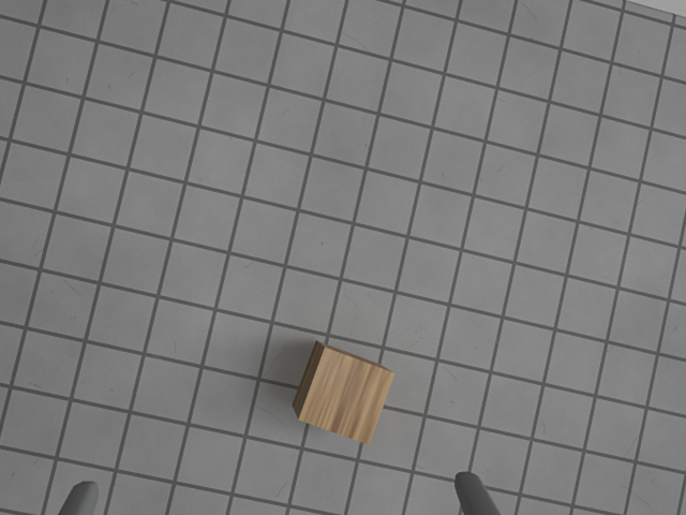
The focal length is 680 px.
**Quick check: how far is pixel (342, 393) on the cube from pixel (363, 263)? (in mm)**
Approximately 70 millimetres.

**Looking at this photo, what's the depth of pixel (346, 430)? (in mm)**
Approximately 304 millimetres.

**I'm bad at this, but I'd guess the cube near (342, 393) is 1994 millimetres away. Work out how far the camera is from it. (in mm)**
Approximately 304 millimetres.

